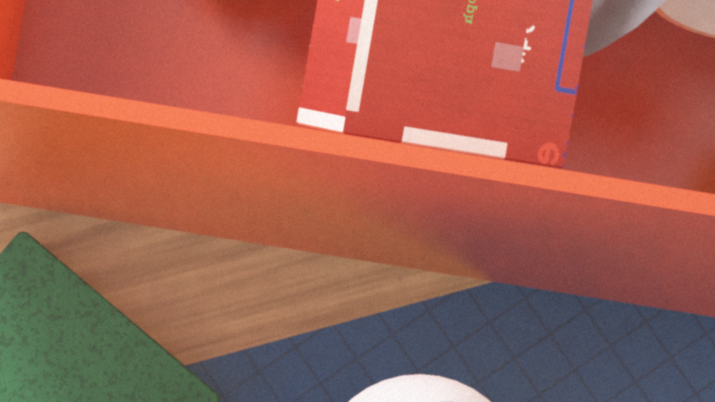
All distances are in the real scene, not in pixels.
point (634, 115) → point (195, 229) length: 0.19 metres
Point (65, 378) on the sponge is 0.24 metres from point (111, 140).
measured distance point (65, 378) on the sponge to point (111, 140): 0.24 metres
